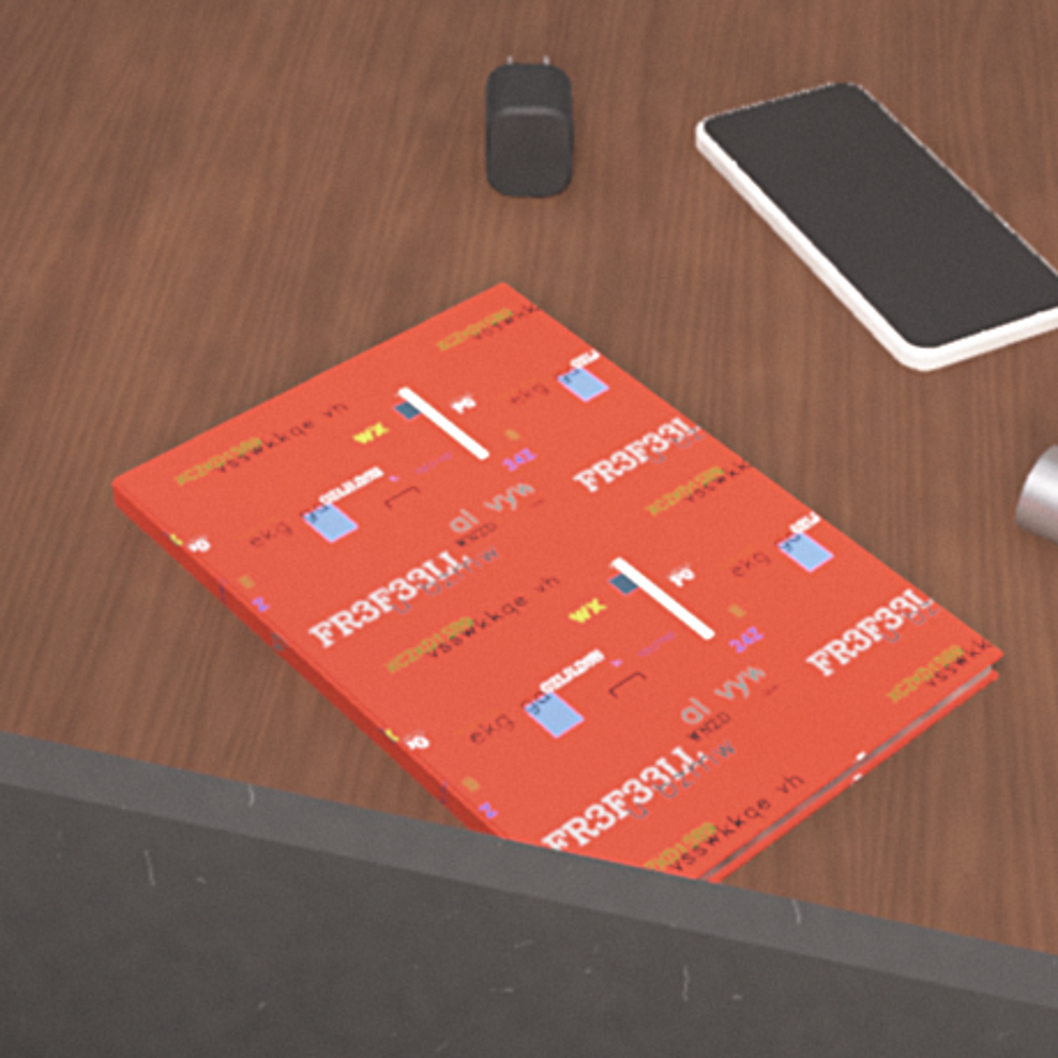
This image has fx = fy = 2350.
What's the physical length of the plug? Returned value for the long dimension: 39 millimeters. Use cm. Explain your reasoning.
Physical span = 3.9 cm (your figure)
No estimate is needed, so the answer is 3.9 cm.
